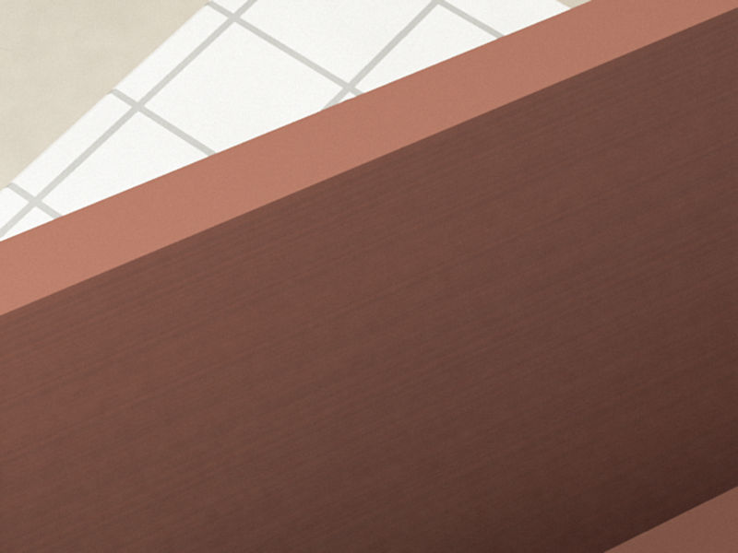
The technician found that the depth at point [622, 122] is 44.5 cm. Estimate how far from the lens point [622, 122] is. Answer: The stated value is 44.5 cm.
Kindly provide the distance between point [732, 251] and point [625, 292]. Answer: It comes to 3.3 cm.
